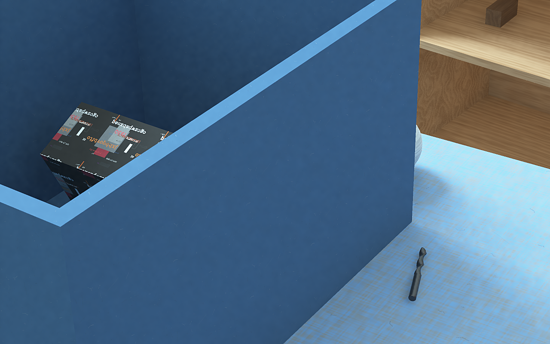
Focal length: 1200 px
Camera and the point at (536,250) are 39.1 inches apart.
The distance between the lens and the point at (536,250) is 39.1 inches.
